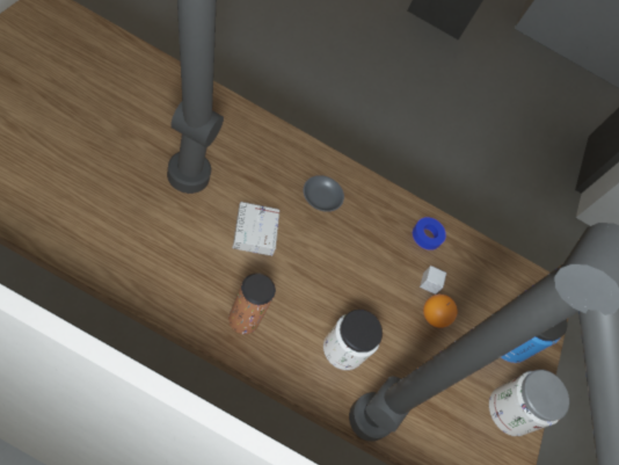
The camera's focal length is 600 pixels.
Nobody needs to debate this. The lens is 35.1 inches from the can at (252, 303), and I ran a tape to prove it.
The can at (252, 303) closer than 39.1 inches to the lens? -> Yes
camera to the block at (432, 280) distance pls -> 44 inches
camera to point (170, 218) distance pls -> 42.2 inches
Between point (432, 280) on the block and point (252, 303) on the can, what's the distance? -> 15.3 inches
